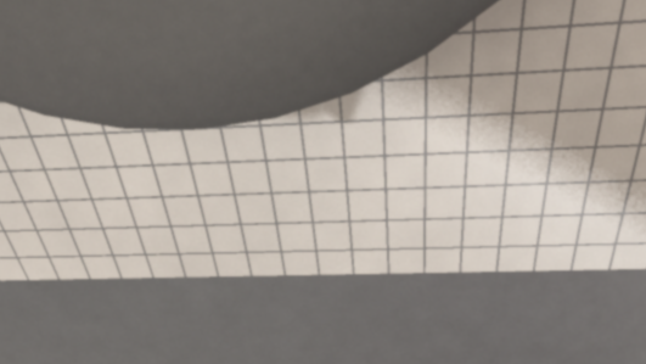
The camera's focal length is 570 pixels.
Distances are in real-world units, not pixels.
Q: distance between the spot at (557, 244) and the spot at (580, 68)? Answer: 6.9 cm
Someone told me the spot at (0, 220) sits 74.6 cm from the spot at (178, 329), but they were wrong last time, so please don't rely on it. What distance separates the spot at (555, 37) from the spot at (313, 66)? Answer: 7.3 cm
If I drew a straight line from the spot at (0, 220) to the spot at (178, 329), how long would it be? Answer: 106.4 cm
